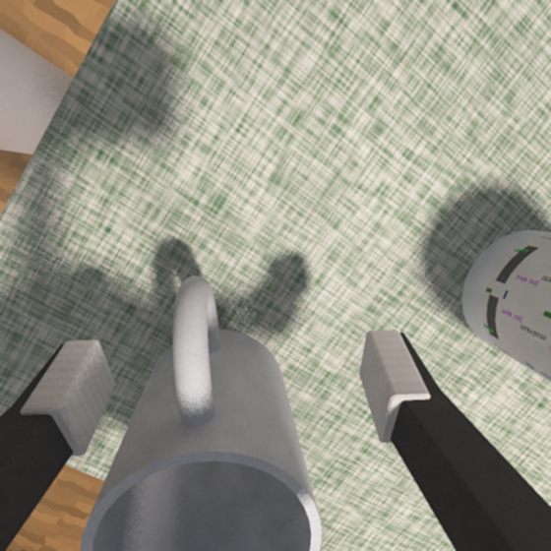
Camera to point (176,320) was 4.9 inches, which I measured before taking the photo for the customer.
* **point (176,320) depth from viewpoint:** 4.9 inches
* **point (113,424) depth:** 8.5 inches
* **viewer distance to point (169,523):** 6.6 inches
